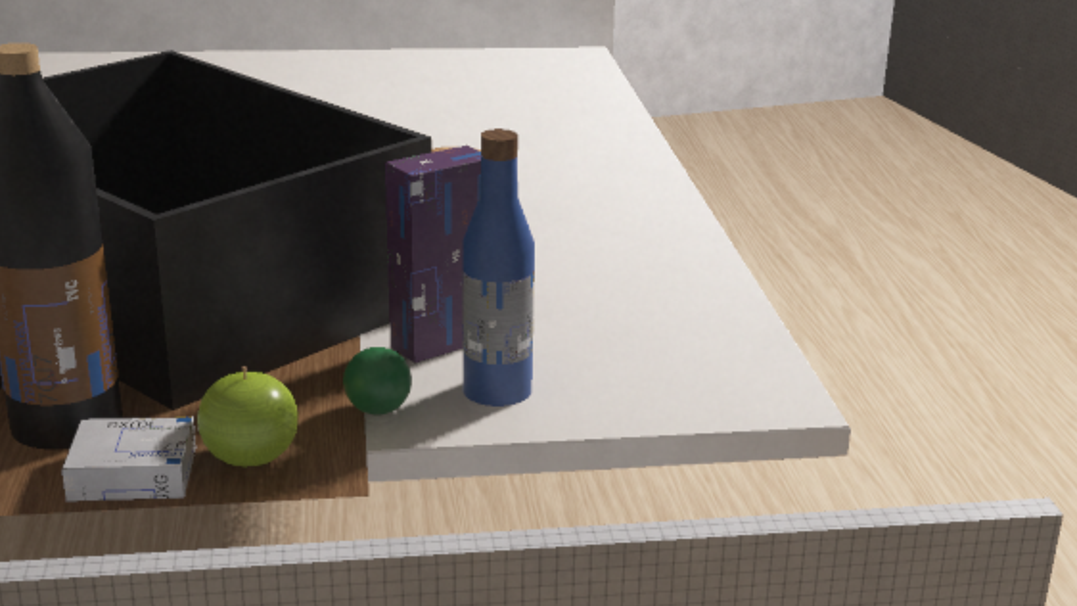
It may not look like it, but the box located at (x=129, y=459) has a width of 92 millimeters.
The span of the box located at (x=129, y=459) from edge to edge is 92 millimeters.
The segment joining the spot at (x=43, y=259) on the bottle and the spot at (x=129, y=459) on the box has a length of 162 millimeters.
